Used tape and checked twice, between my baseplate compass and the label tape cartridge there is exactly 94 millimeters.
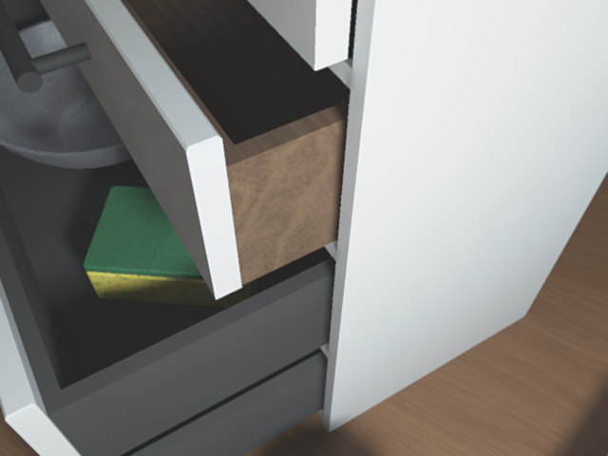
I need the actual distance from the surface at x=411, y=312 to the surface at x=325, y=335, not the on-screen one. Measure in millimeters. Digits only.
51
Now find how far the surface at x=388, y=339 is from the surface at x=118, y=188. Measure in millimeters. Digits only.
187
